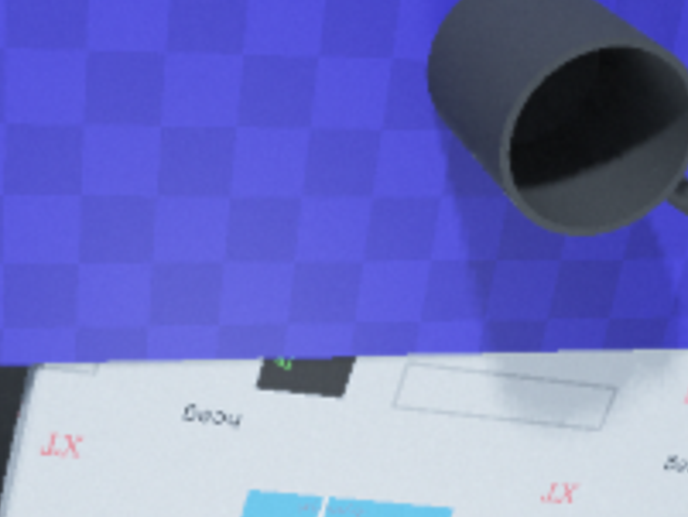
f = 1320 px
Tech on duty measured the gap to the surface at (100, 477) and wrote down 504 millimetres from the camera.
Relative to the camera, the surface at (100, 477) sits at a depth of 504 millimetres.
